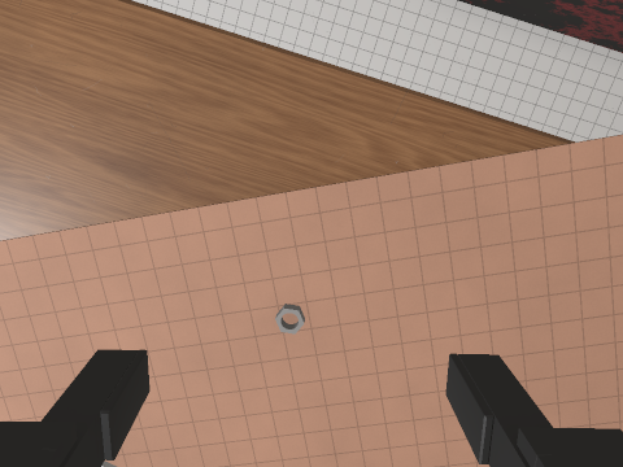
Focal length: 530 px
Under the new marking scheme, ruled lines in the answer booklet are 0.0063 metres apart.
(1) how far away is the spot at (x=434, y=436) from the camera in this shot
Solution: About 0.284 metres.
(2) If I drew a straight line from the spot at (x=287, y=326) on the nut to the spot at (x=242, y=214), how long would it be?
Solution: About 0.061 metres.
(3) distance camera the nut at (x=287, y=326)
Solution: About 0.271 metres.
